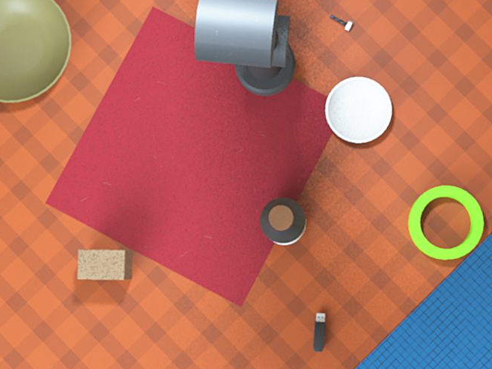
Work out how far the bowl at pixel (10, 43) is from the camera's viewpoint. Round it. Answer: approx. 5 ft
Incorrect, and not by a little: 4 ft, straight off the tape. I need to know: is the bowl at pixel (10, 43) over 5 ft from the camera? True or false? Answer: false
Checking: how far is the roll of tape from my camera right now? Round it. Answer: approx. 4 ft
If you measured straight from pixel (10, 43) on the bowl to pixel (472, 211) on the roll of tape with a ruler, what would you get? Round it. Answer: approx. 2 ft
